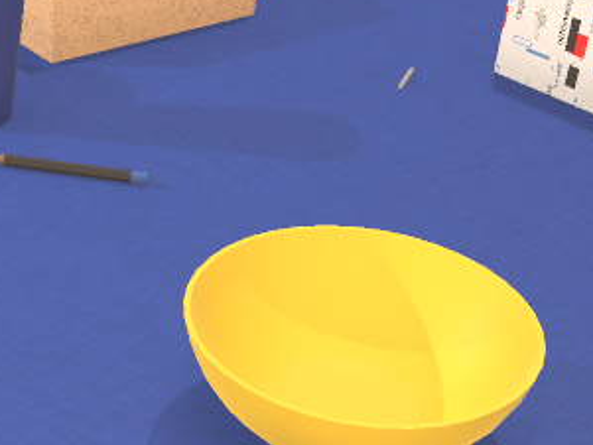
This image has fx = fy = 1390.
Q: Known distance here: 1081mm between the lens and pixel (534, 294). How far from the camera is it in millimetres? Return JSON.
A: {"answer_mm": 1081}
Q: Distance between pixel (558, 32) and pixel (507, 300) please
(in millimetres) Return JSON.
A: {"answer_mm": 530}
